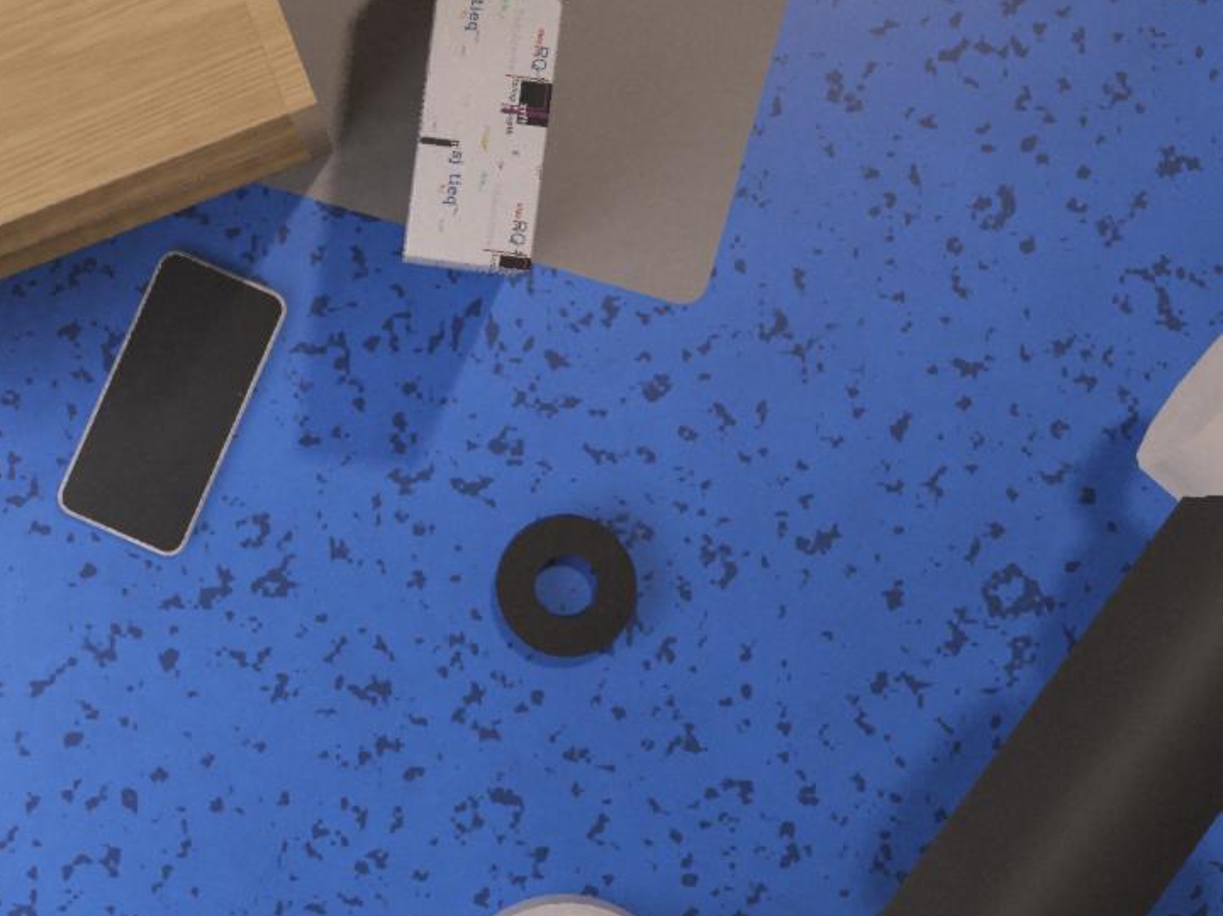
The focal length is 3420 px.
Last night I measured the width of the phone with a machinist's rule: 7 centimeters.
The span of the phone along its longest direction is 14 centimeters.
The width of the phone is 7 centimeters.
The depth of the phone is 174 centimeters.
